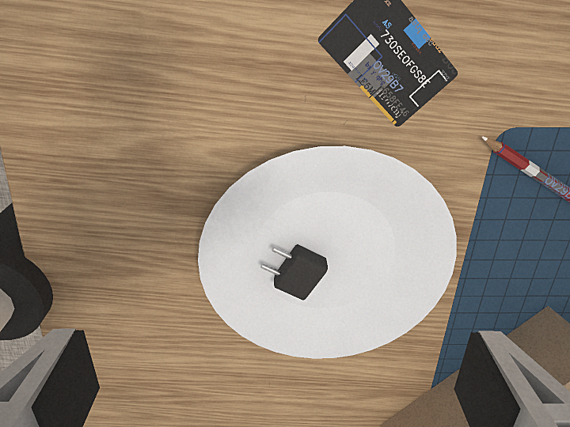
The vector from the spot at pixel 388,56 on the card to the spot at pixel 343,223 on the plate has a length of 13 cm.
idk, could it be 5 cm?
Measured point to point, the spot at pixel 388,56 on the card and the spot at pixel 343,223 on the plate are 13 cm apart.
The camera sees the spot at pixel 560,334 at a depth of 38 cm.
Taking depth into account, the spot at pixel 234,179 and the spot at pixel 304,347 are 17 cm apart.
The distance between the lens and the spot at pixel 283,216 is 35 cm.
